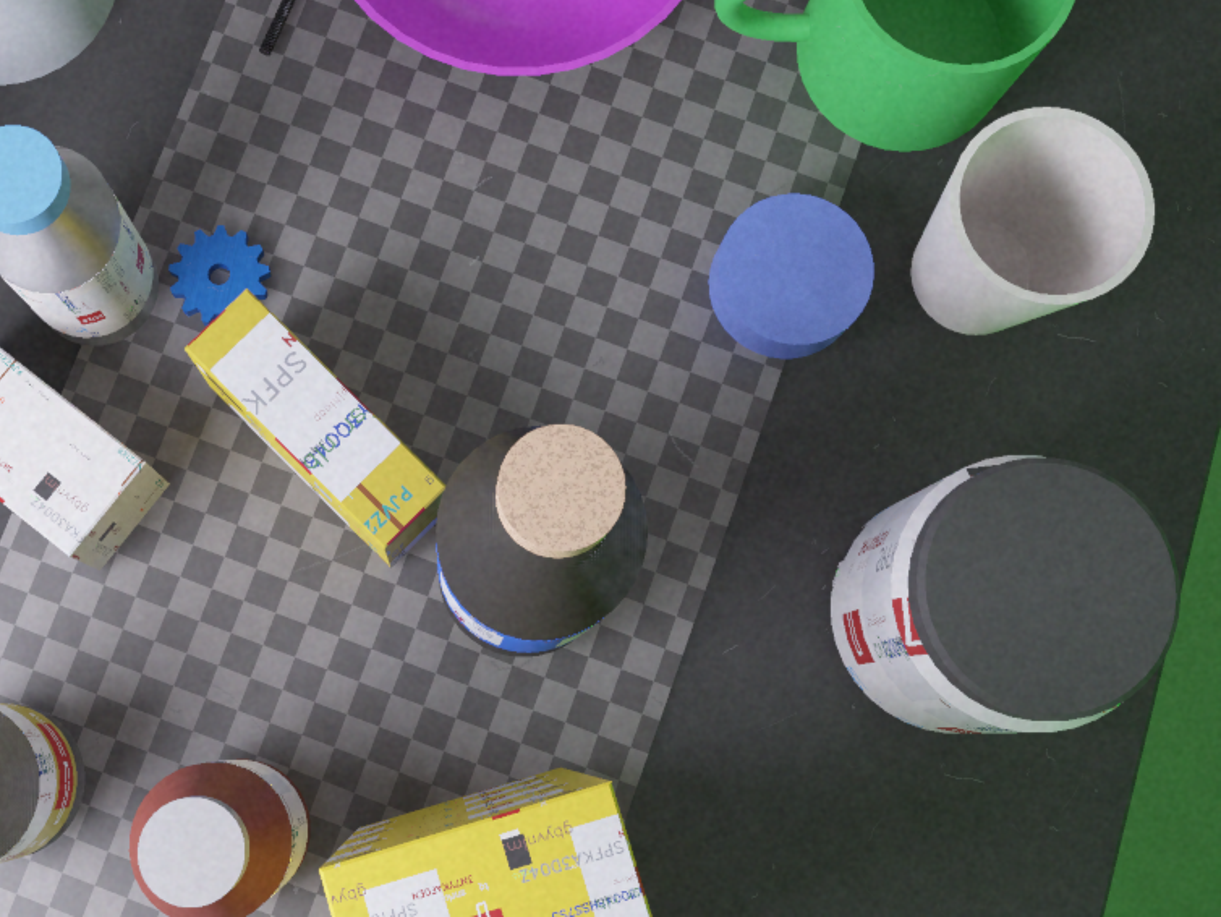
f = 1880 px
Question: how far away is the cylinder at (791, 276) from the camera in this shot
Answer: 66.1 cm

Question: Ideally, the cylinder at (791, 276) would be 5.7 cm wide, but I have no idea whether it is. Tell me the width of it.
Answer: 5.9 cm

